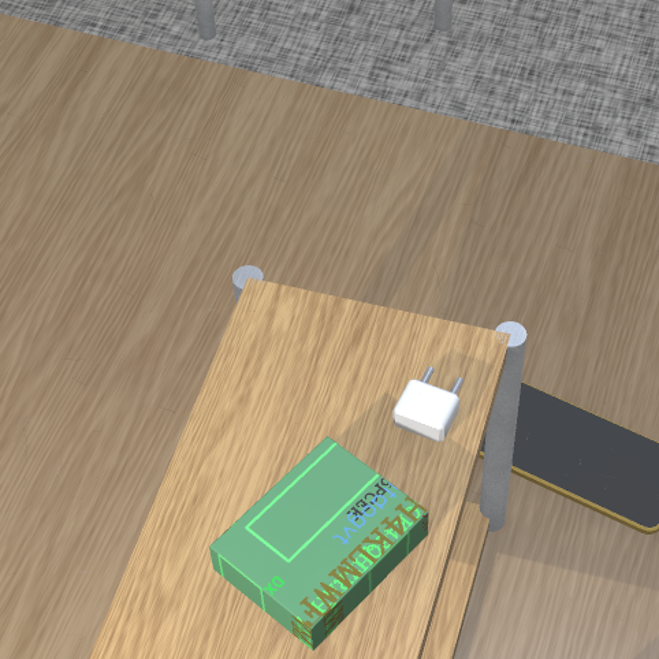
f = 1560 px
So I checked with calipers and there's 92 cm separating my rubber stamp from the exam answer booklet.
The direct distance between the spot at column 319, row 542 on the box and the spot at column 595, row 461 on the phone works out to 37.5 cm.
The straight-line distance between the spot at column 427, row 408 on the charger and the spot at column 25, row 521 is 38.6 cm.
